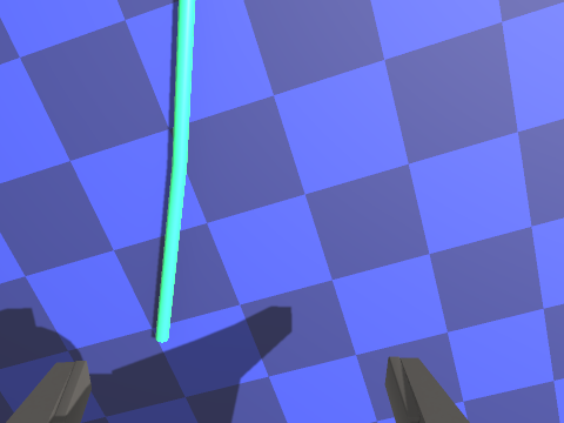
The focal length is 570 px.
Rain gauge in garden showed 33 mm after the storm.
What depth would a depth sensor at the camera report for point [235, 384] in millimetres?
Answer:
roughly 163 mm
